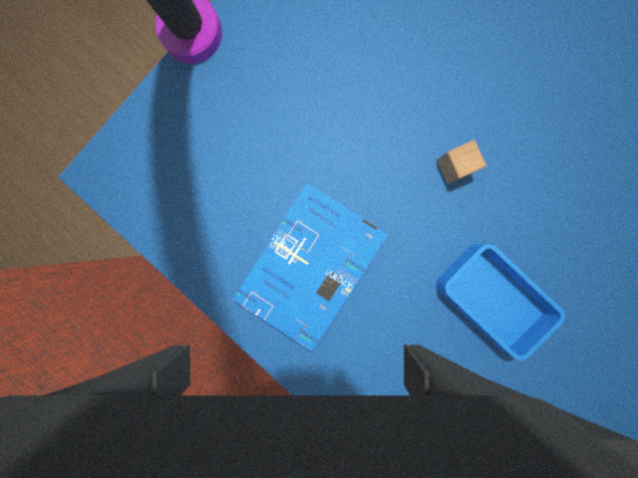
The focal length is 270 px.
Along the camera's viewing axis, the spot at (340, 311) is 40.1 cm out.
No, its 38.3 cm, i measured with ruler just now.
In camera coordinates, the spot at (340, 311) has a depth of 38.3 cm.
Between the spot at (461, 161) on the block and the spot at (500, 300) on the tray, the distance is 19.5 cm.
